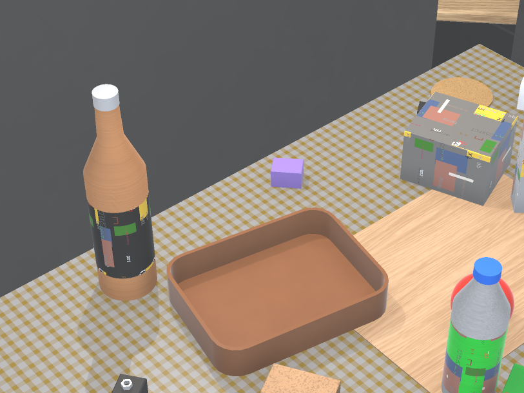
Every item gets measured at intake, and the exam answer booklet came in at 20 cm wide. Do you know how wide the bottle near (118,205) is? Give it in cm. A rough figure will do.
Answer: 7 cm
